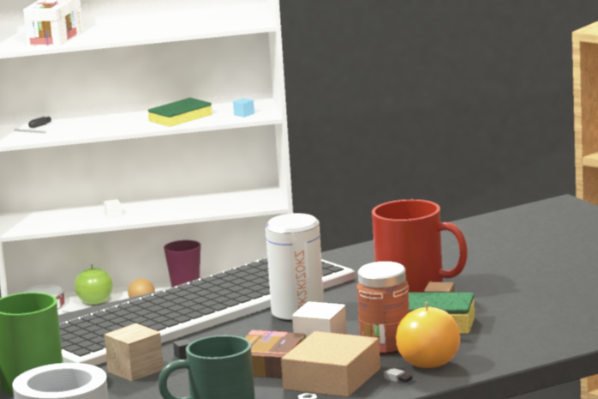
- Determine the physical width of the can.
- 0.2 feet
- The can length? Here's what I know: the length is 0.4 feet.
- 0.4 feet
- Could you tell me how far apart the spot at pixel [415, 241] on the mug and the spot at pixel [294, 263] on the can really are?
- 0.5 feet
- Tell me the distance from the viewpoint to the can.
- 10.5 feet
